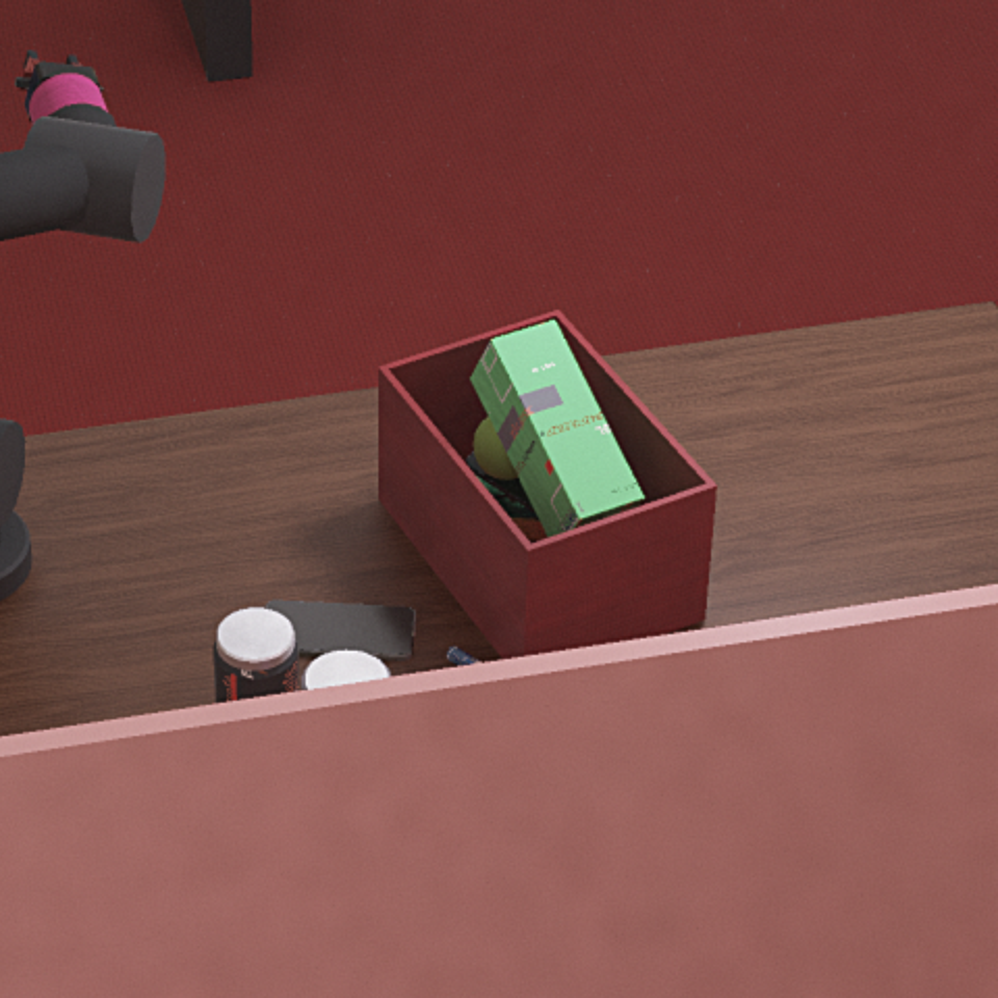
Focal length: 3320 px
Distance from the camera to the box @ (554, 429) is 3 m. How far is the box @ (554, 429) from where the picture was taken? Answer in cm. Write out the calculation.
Depth: about 300.0 cm (given)
So the depth is 300.0 cm.
